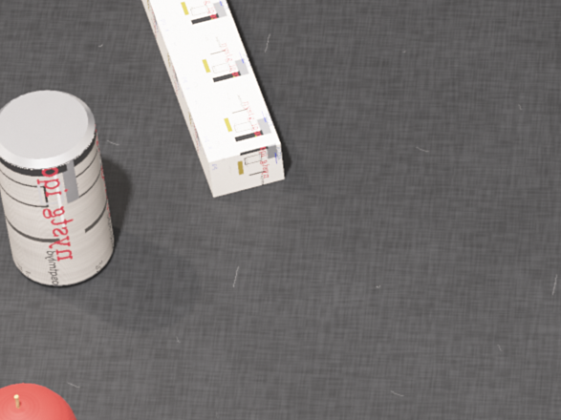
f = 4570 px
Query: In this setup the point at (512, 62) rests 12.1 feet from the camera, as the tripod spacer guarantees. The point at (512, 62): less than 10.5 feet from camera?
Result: No
